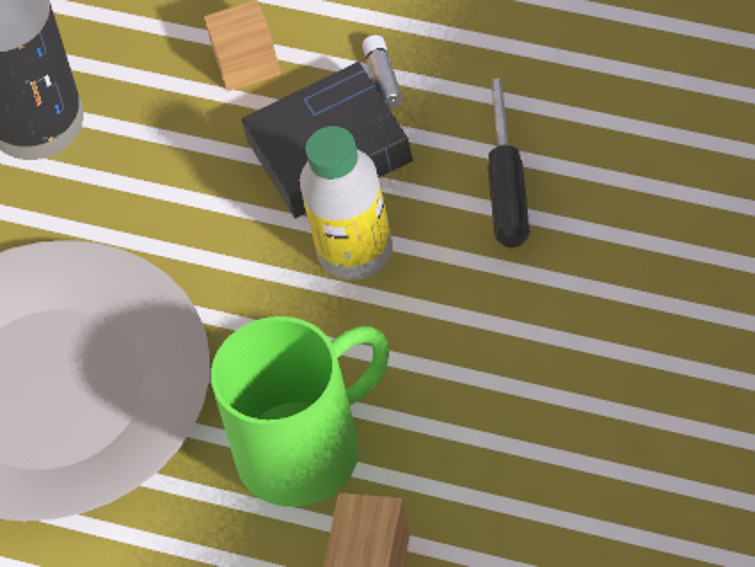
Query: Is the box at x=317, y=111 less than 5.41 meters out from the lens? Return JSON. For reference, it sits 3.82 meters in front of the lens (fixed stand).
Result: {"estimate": true}
